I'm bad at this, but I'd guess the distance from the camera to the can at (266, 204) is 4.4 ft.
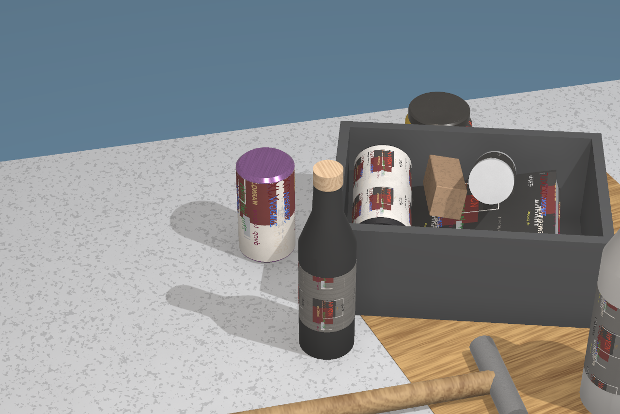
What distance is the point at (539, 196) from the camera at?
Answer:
The point at (539, 196) sits about 5.3 ft away.
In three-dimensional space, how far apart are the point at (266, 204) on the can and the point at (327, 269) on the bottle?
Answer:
Close to 0.6 ft.
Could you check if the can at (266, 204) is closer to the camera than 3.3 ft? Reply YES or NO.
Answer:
NO
